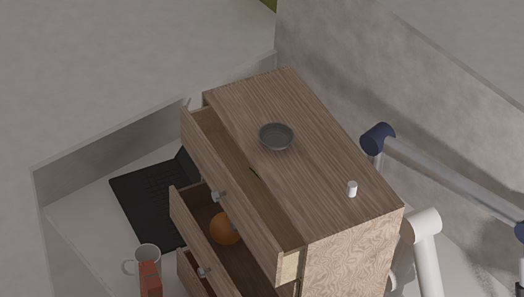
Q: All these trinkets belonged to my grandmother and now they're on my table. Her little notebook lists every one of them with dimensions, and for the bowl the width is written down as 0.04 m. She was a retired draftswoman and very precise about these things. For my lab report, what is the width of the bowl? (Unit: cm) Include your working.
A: Actual span = 4.0 cm (as stated)
No estimate is needed, so the answer is 4.0 cm.
